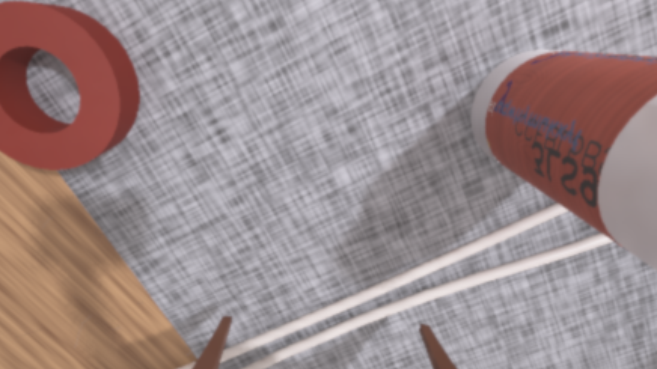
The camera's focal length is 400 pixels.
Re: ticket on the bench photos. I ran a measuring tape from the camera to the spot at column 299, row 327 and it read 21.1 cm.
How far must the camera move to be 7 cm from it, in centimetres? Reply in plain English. It works out to 14.1 cm.
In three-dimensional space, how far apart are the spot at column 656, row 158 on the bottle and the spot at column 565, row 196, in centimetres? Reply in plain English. 3.4 cm
